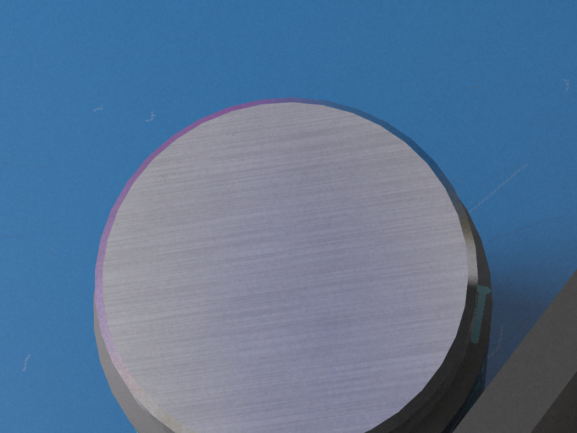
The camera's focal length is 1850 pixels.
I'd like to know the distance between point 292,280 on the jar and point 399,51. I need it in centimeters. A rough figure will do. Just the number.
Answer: 17
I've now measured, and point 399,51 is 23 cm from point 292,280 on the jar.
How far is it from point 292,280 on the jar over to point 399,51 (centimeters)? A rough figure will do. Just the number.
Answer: 23
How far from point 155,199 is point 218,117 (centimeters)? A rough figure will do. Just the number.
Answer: 3
